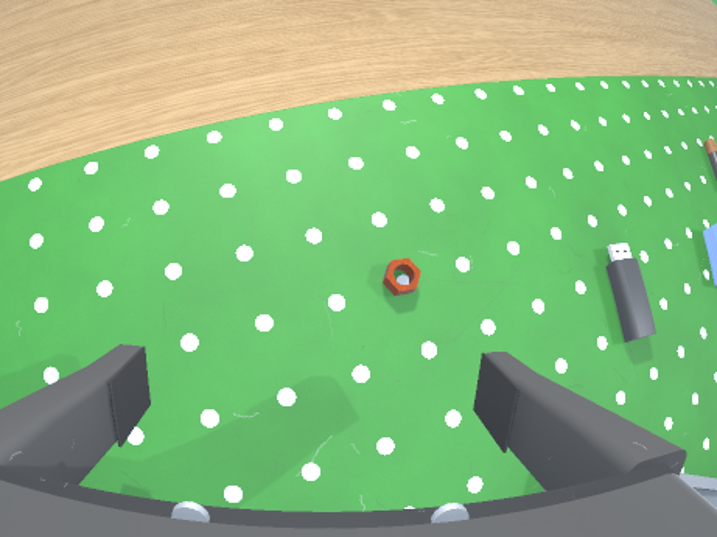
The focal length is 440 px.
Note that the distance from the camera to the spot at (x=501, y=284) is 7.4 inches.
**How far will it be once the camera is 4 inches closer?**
3.4 inches

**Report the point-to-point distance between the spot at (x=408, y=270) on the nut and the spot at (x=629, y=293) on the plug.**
4.5 inches

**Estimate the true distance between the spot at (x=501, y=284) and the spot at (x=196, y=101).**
47.1 inches

